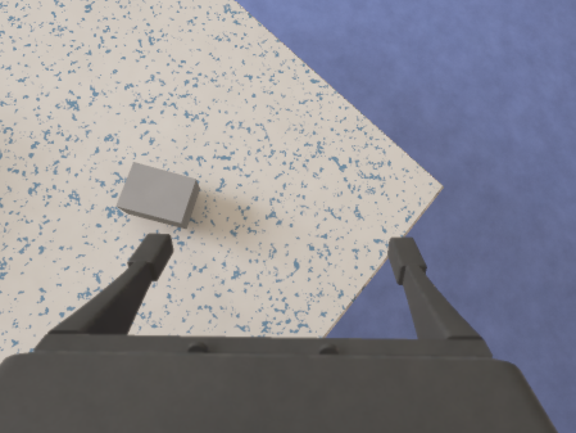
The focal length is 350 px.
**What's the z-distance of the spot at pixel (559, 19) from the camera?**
approx. 1089 mm

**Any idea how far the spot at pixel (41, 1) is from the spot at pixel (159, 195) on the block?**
approx. 165 mm

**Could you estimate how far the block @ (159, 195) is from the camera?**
approx. 201 mm

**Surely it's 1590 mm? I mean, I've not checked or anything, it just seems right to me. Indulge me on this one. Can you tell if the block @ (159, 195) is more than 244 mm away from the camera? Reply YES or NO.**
NO

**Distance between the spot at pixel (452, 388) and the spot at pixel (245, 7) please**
approx. 1080 mm

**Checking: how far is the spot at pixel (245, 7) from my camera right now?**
approx. 955 mm

